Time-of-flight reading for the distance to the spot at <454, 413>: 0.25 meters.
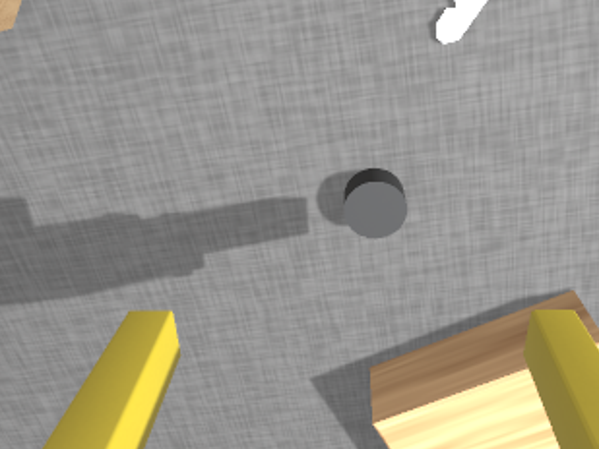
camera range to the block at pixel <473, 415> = 0.25 meters
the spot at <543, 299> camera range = 0.27 meters
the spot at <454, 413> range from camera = 0.25 meters
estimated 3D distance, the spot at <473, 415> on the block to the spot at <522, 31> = 0.17 meters
